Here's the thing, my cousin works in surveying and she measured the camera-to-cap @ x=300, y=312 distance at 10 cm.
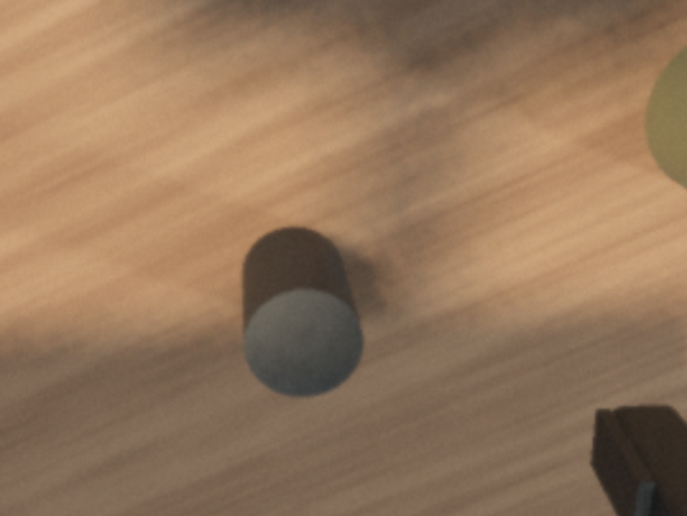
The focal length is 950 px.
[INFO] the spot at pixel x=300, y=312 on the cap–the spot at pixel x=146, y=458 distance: 4 cm
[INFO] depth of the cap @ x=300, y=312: 10 cm
